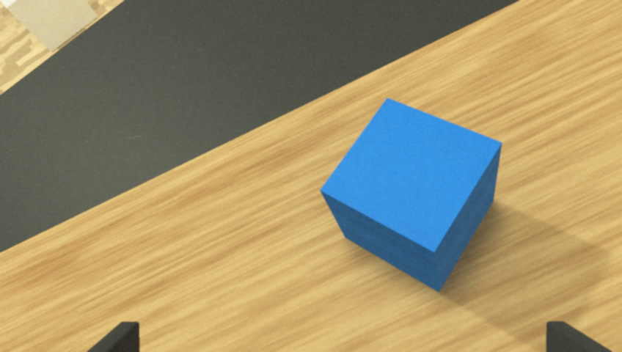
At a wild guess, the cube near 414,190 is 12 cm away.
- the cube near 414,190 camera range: 16 cm.
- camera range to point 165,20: 31 cm.
